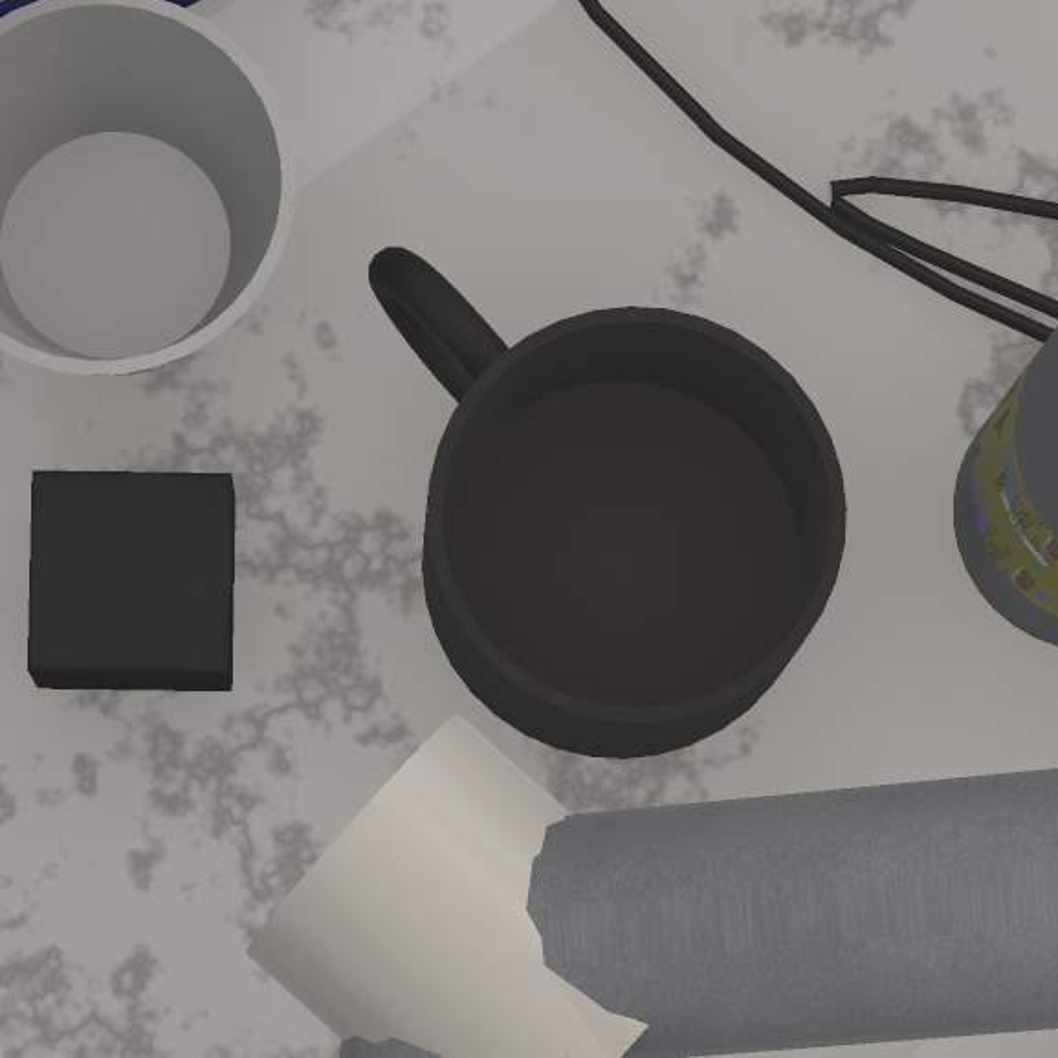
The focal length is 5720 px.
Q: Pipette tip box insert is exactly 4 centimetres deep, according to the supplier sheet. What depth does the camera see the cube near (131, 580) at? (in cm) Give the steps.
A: Real size ≈ 4.2 cm
Opposite edges: (30, 579), (234, 582)
Apparent size = sqrt((234 - 30)^2 + (582 - 579)^2) = 204 px
Depth = focal length * real size / apparent size = 5720 * 4.2 / 204 = 117.8 cm
